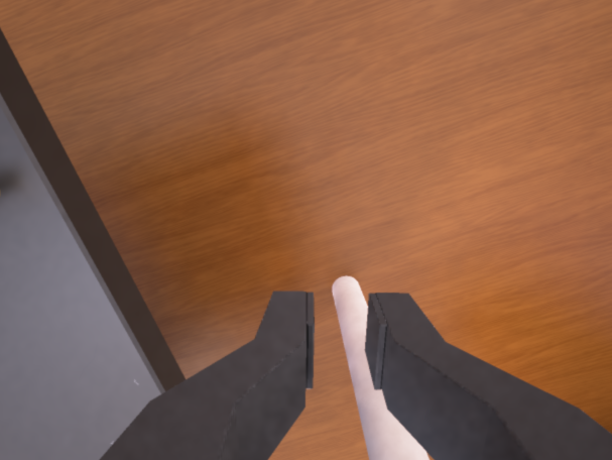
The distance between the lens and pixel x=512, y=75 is 0.952 metres.
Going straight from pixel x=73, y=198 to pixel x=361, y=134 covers 0.879 metres.
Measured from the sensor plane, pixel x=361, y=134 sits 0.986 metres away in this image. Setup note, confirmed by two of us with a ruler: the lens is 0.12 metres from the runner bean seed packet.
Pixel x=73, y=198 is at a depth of 0.201 metres.
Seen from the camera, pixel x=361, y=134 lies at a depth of 0.986 metres.
